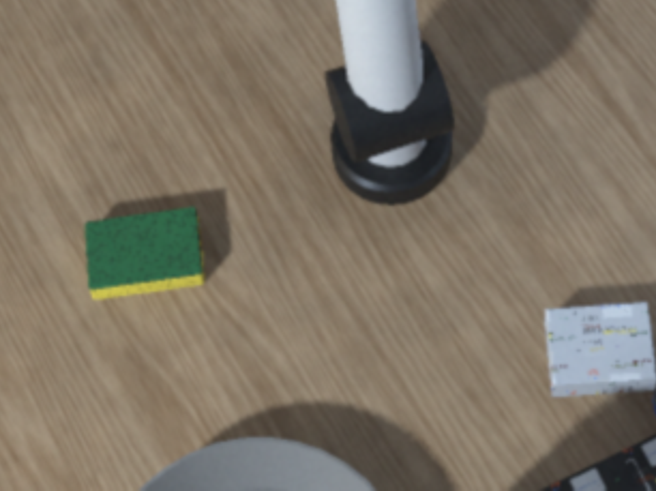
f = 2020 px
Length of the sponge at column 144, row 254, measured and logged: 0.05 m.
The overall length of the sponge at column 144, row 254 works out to 0.05 m.
